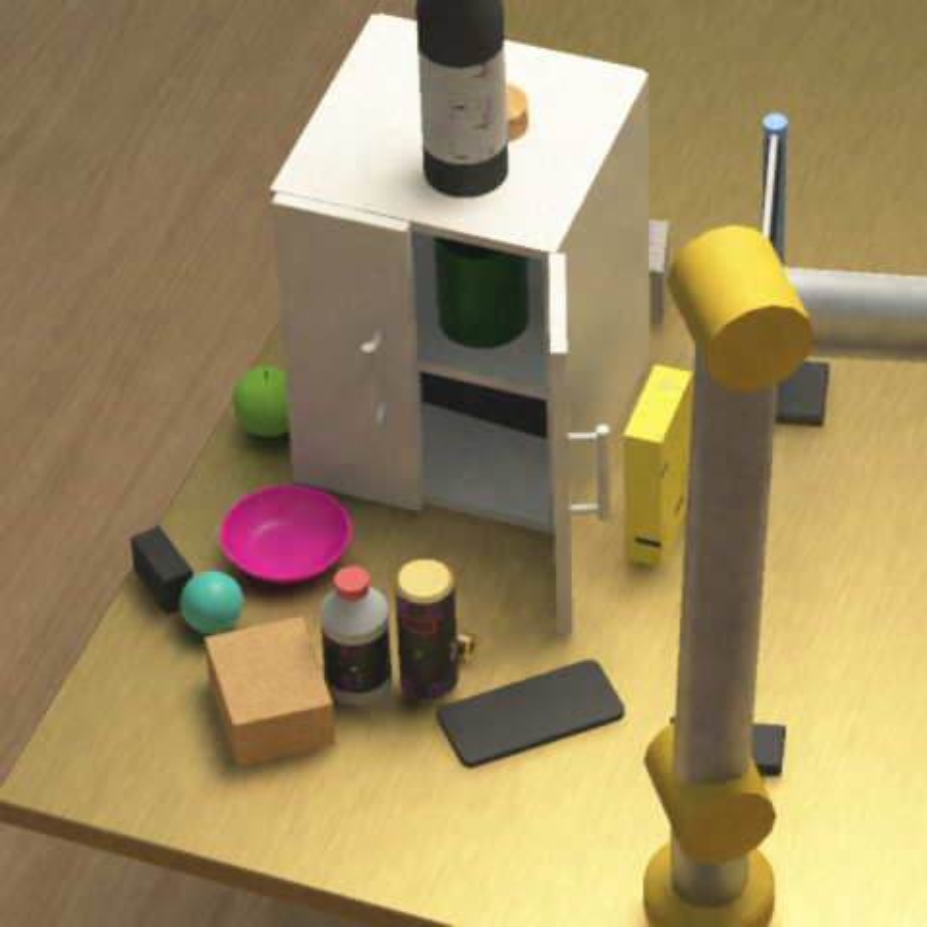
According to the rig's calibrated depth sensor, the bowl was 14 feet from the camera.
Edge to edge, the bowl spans 0.4 feet.
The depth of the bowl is 14 feet.
